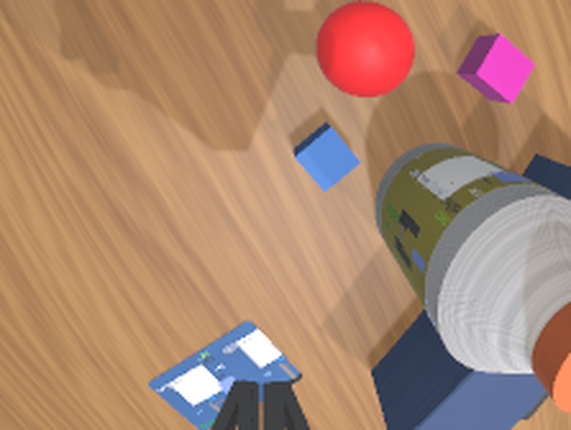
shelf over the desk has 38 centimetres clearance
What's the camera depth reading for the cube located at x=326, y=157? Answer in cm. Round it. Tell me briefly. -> 19 centimetres from the camera.
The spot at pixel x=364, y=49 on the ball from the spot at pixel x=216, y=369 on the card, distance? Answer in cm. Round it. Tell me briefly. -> About 20 centimetres, straight-line.
